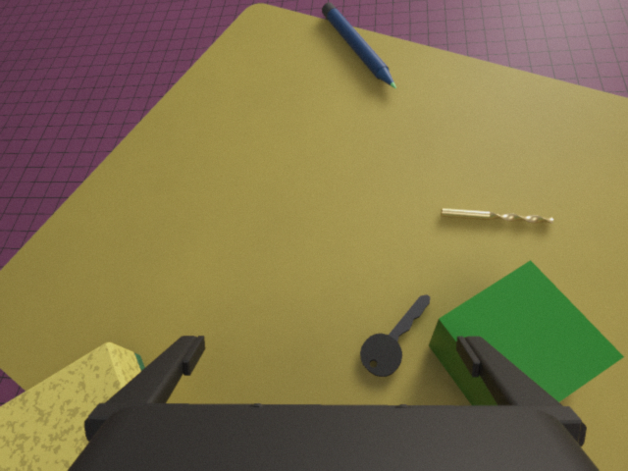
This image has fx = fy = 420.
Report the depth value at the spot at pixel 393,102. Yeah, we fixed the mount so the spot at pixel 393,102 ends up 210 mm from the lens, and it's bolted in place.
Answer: I'll go with the given 210 mm.
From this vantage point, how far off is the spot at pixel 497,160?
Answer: That's 185 mm.
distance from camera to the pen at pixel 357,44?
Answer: The camera is 223 mm from the pen at pixel 357,44.
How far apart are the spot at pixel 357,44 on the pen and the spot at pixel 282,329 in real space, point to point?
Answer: It comes to 154 mm.
